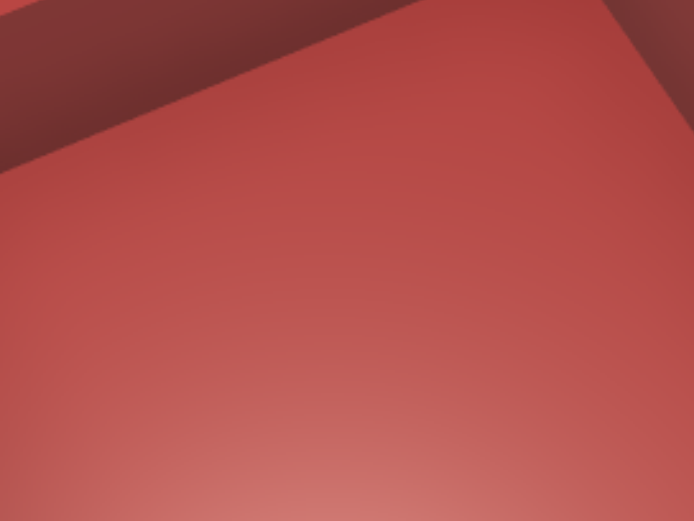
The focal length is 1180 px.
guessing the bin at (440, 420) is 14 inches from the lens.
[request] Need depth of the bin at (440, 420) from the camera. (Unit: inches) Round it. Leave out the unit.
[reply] 11
